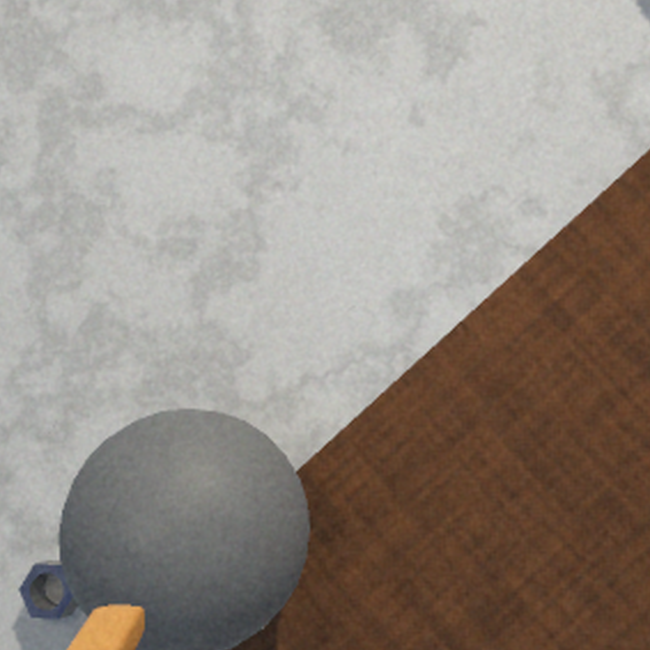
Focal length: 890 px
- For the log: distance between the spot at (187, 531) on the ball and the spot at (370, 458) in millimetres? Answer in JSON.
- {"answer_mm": 72}
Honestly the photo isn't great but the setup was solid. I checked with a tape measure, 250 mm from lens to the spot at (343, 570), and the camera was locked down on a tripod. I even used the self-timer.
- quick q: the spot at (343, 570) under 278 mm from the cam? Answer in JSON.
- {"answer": true}
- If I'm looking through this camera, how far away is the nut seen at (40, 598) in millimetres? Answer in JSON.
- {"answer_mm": 267}
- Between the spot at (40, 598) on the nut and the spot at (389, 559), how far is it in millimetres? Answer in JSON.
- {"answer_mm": 104}
